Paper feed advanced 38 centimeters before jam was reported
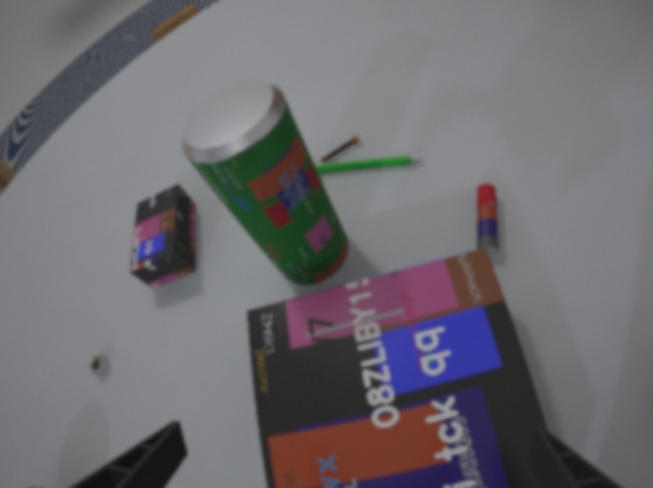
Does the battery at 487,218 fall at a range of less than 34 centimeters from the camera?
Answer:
yes
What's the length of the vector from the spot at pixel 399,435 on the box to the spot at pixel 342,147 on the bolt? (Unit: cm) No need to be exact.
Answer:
~23 centimeters
